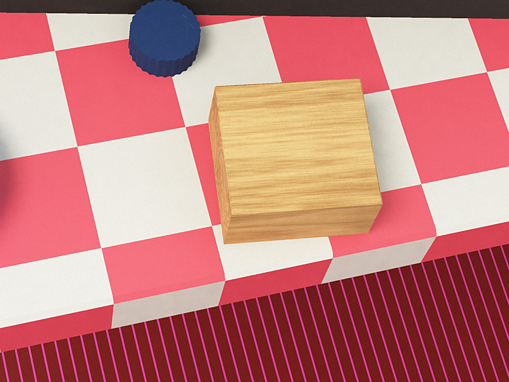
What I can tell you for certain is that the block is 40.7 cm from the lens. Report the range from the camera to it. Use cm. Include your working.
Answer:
Distance from the camera ~ 40.7 cm (from the question)
No estimate is needed, so the answer is 40.7 cm.
